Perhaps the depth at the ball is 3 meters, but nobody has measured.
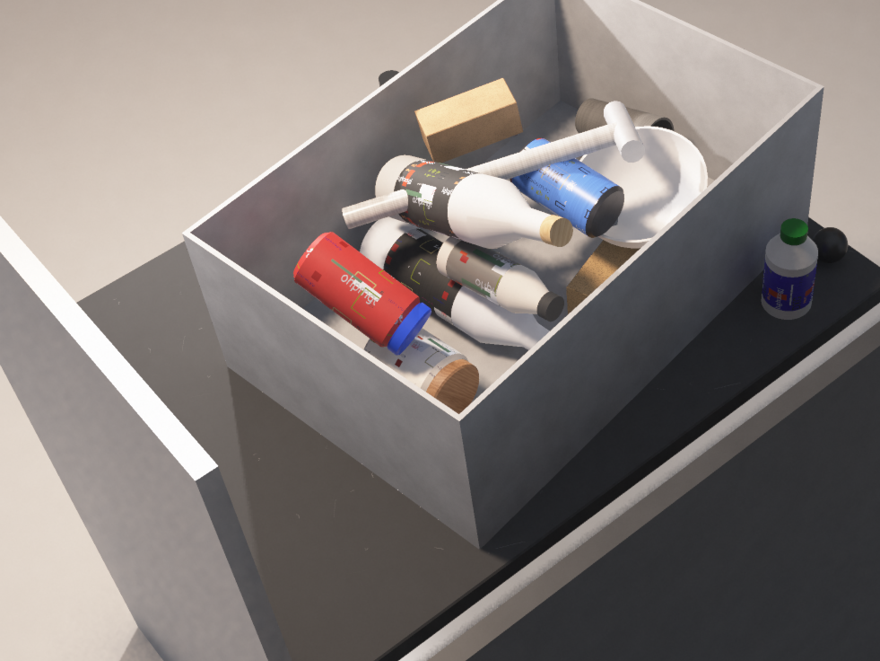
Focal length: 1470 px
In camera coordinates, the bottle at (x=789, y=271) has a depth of 1.65 meters.
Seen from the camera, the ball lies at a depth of 1.73 meters.
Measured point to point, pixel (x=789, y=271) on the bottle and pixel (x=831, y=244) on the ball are 0.11 meters apart.
